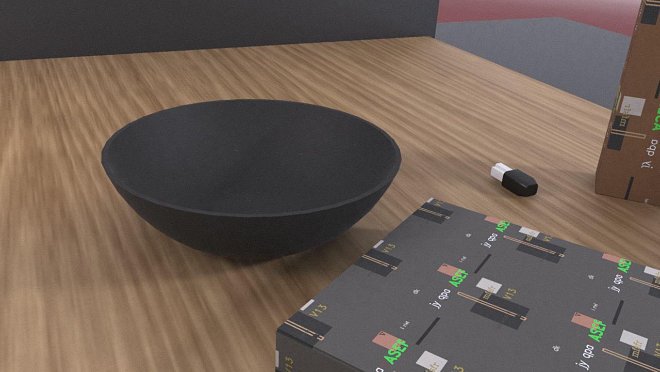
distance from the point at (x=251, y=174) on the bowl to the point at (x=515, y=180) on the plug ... 19.1 cm
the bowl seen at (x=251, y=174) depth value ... 43.5 cm
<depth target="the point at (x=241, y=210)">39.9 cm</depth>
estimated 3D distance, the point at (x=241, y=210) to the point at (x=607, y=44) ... 528 cm
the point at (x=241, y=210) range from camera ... 39.9 cm
